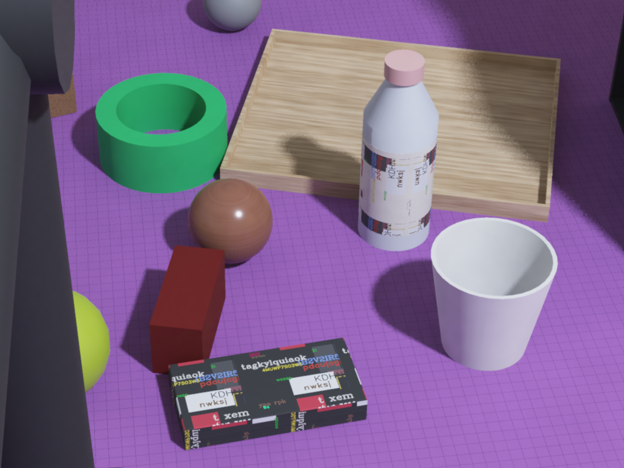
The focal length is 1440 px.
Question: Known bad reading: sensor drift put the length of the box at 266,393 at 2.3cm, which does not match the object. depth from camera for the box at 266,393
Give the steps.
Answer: Real size ≈ 13.0 cm
Edge pixels: (175, 407), (358, 377)
Size in pixels = √((358 - 175)² + (407 - 377)²) = 185 px
Depth = focal length · real size / size in pixels = 1440 · 13.0 / 185 = 101.2 cm
